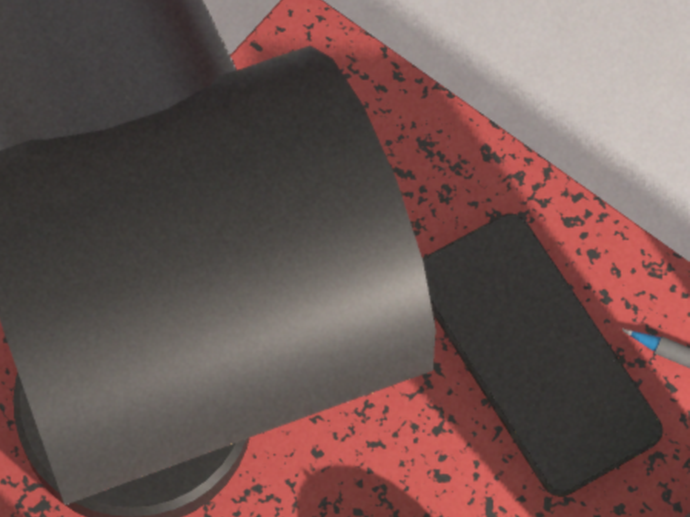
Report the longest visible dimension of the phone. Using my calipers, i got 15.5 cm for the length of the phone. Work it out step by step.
Actual size ≈ 15.5 cm, as given
No estimate is needed, so the answer is 15.5 cm.
